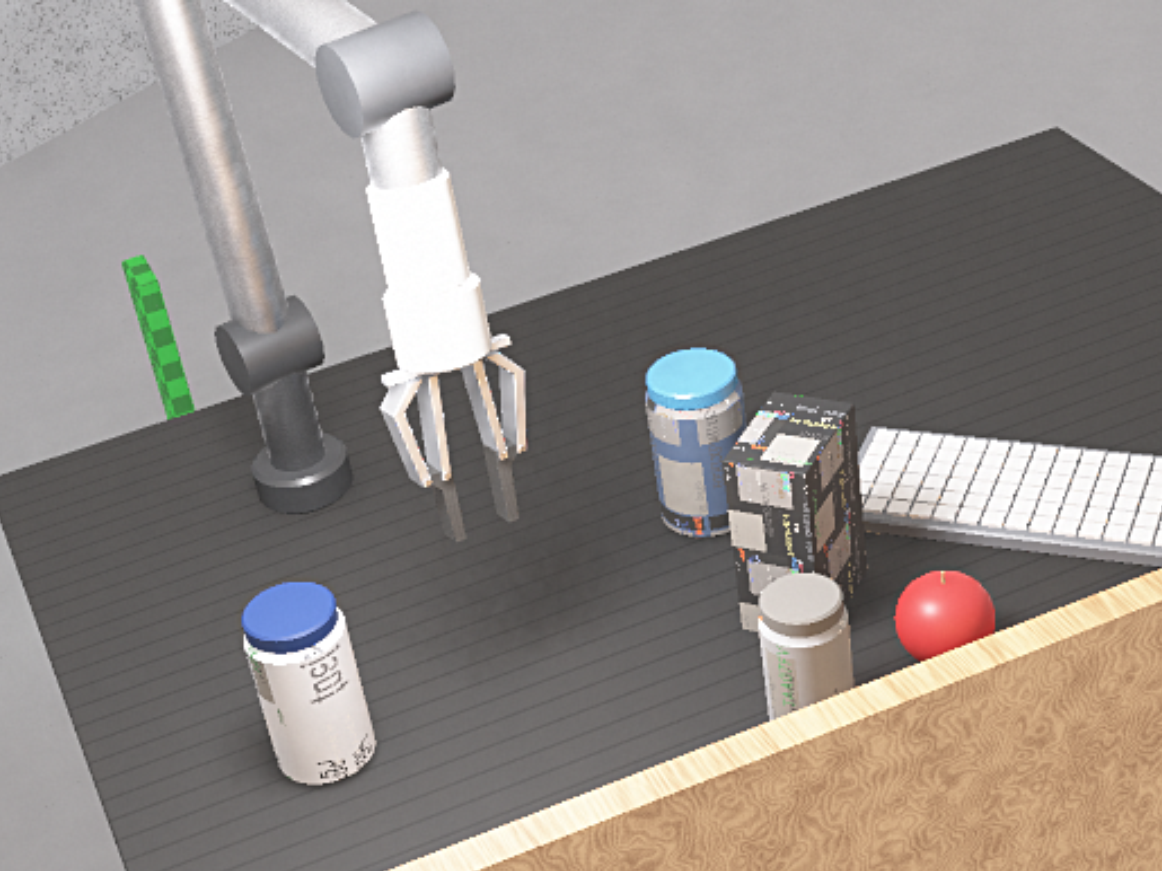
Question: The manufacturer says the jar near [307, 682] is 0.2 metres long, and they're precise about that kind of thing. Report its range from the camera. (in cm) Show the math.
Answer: Actual size = 20.0 cm (given)
Edge pixels: (280, 584), (336, 779)
Size in pixels = √((336 - 280)² + (779 - 584)²) = 203 px
Focal length ≈ 2200 px
Depth = focal length × actual size / size in pixels = 2200 × 20.0 / 203 = 216.7 cm
